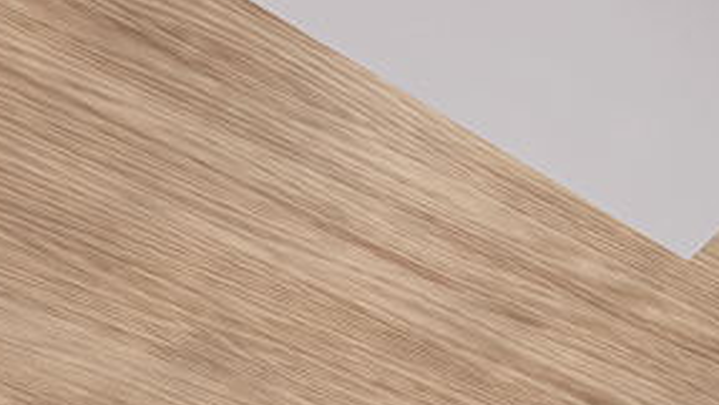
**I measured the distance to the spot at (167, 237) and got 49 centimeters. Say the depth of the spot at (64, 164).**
47 centimeters.

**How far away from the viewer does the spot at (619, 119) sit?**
45 centimeters.

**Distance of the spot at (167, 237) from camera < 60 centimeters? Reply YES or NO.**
YES.

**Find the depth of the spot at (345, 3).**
42 centimeters.

